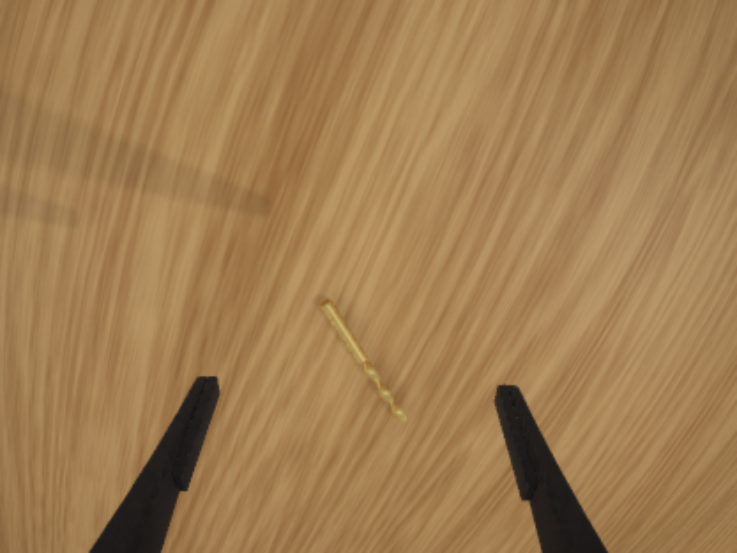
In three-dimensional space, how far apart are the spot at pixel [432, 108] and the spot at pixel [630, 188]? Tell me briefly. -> About 81 mm apart.
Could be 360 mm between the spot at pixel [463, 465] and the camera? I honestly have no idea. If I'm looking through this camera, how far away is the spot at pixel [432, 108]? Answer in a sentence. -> The camera is 154 mm from the spot at pixel [432, 108].
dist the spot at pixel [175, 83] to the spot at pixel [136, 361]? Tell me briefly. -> 99 mm
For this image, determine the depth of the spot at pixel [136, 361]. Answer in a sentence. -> It's about 179 mm away.
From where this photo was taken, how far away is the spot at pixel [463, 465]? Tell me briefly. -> About 219 mm from the camera.
